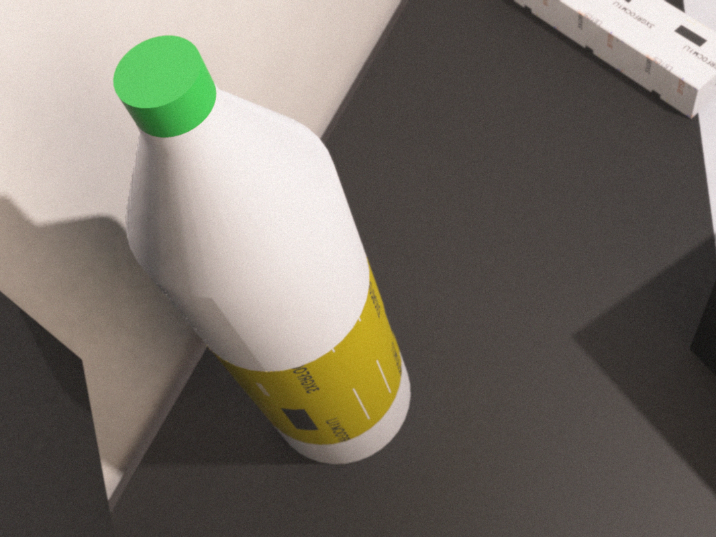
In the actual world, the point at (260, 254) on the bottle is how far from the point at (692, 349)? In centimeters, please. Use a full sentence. The point at (260, 254) on the bottle and the point at (692, 349) are 31.3 cm apart.
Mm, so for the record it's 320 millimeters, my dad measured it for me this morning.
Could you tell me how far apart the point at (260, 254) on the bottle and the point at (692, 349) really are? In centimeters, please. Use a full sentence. Between the point at (260, 254) on the bottle and the point at (692, 349), the distance is 32 cm.
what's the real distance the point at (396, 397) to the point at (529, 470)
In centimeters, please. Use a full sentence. The vector from the point at (396, 397) to the point at (529, 470) has a length of 9 cm.
